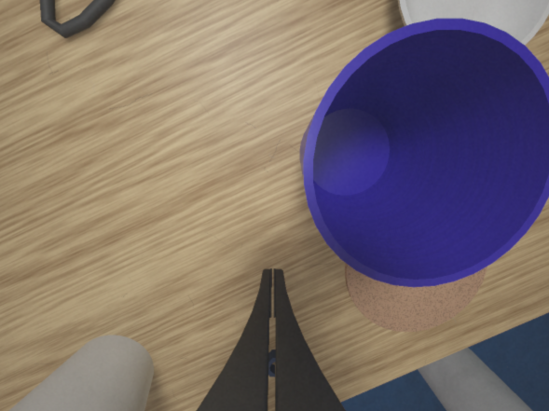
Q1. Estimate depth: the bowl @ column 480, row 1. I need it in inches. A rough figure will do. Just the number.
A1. 6

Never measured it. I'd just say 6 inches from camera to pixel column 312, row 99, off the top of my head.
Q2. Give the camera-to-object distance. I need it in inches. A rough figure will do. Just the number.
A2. 7

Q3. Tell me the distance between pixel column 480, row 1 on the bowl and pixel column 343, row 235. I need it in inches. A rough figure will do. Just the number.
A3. 6

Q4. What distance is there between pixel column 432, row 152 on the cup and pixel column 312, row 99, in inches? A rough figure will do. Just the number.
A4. 3

